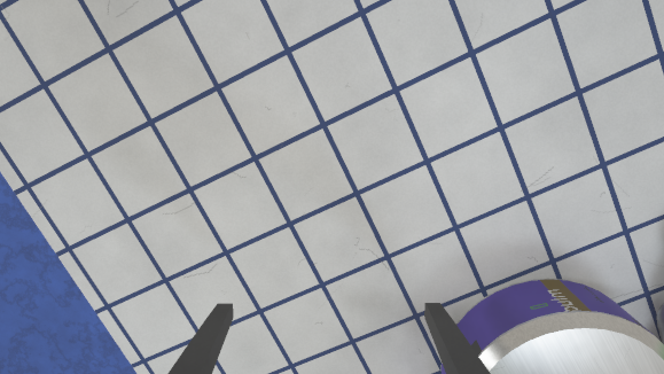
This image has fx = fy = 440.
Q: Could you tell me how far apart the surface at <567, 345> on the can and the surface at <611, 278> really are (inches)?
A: 2
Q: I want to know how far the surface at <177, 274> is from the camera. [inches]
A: 7.6
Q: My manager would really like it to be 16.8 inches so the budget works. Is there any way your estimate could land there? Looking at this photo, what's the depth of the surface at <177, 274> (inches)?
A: 7.6
